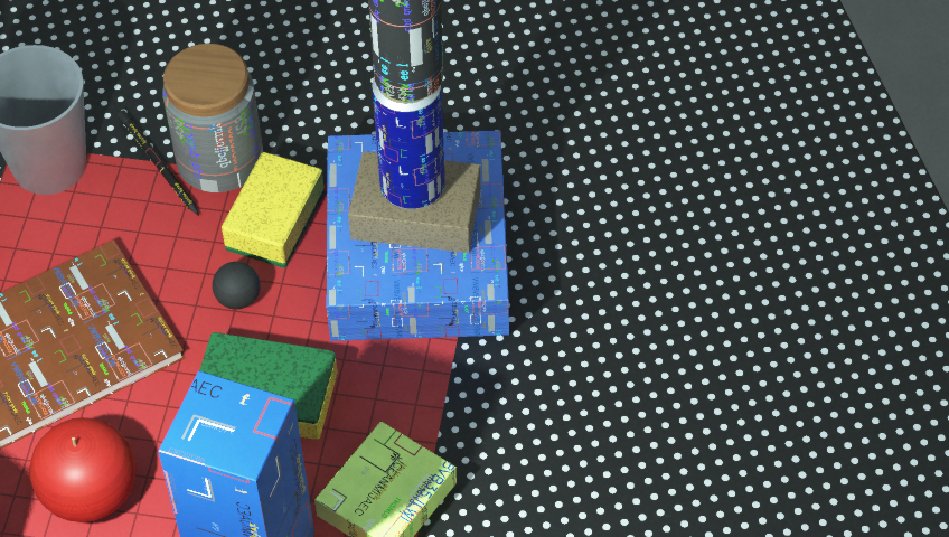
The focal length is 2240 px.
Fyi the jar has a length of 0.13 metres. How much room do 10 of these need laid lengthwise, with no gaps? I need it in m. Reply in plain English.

It works out to 1.3 metres.

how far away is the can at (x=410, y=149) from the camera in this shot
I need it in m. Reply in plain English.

It's 1.74 metres away.

